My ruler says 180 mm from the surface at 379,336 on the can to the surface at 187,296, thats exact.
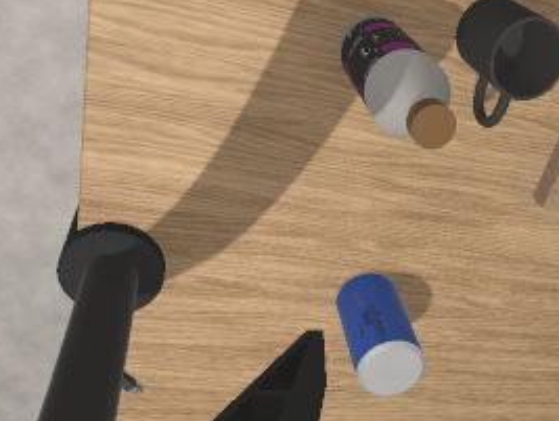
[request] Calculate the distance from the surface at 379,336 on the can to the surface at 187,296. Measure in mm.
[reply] 180 mm
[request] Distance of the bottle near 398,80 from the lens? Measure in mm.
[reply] around 387 mm
